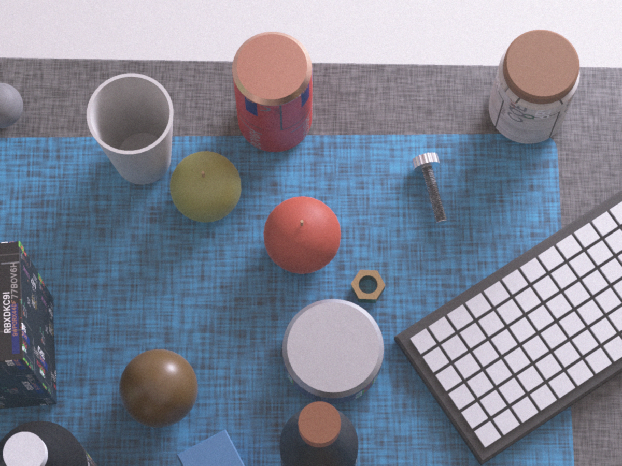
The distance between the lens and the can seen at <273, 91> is 1.4 m.
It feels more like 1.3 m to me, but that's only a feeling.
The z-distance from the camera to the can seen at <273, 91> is 1.4 m.
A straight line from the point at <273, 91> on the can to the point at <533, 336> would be 0.3 m long.
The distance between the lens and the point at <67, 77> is 1.5 m.
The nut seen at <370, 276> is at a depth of 1.4 m.
